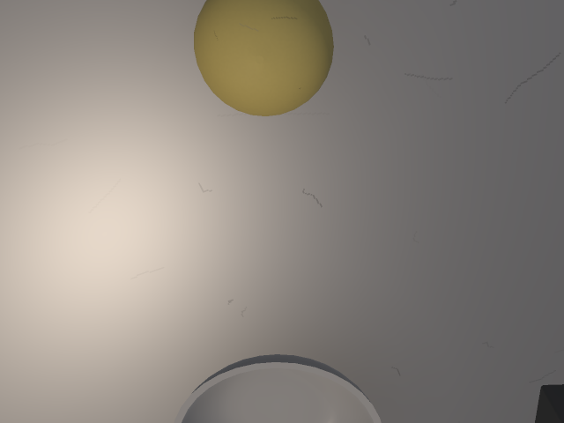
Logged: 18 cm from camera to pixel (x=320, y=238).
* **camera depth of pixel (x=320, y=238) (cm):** 18
